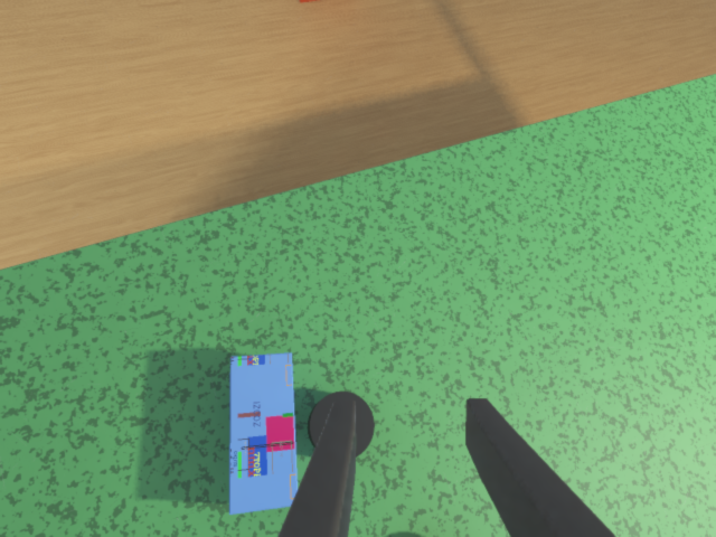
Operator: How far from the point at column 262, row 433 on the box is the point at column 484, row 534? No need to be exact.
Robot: 20 centimetres
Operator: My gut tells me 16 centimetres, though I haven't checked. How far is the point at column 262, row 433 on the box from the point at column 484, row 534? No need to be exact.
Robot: 20 centimetres
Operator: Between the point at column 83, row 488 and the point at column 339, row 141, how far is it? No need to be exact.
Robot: 107 centimetres
